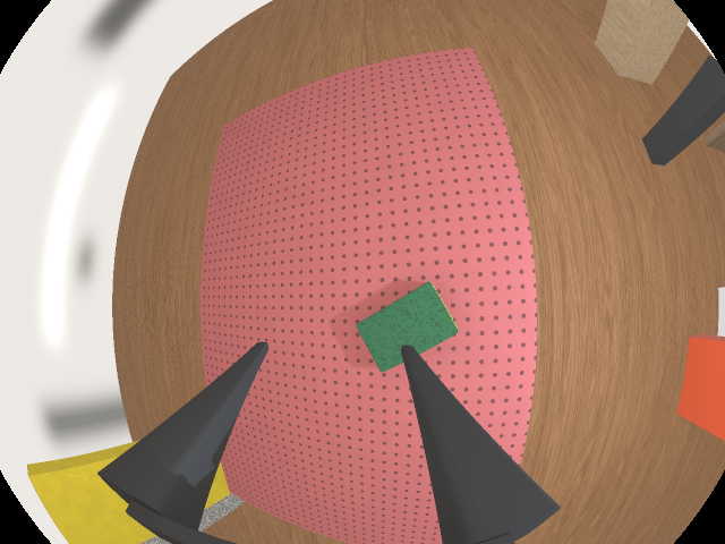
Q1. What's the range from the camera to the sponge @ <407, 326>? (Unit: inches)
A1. 12.2 inches

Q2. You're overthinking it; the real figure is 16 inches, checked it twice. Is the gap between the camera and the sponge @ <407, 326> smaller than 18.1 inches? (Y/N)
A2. Y

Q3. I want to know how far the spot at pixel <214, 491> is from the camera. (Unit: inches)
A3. 43.9 inches

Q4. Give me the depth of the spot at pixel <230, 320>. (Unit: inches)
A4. 23.4 inches

